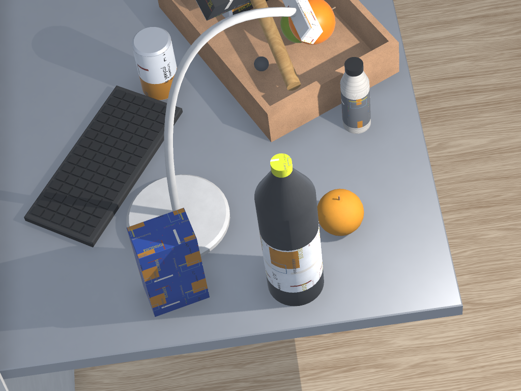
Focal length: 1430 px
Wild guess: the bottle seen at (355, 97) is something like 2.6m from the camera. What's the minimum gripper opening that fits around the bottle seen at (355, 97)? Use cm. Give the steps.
Depth ~ 230.3 cm
Edge pixels: (341, 96), (369, 94)
Apparent span = sqrt((369 - 341)**2 + (96 - 94)**2) = 28 px
True span = depth * apparent span / focal length = 230.3 * 28 / 1430 = 4.5 cm
